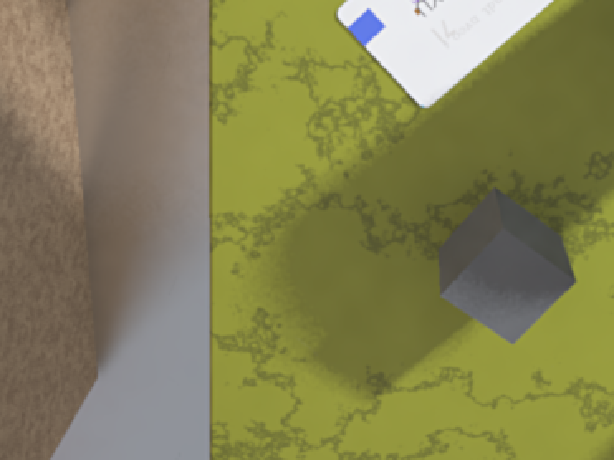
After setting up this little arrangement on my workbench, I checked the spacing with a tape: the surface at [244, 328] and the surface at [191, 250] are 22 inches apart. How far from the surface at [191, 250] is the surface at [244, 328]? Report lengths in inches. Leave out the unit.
22
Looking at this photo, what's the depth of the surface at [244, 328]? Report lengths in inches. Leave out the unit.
12.3
